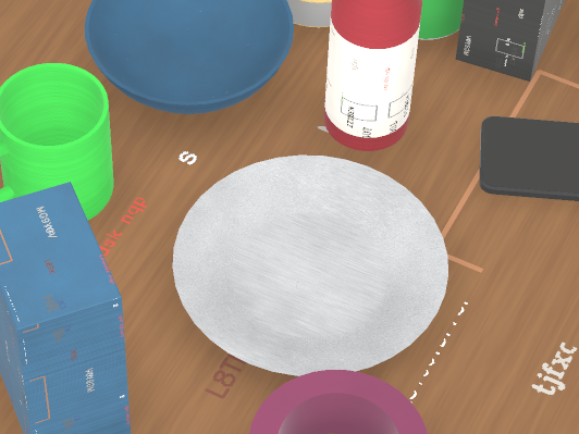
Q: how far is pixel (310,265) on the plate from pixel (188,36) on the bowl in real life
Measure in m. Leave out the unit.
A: 0.23
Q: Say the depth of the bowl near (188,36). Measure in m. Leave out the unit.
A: 1.46
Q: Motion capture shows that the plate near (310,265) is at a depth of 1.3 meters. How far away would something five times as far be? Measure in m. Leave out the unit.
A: 6.5
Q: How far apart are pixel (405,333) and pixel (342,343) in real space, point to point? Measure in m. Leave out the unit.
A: 0.04
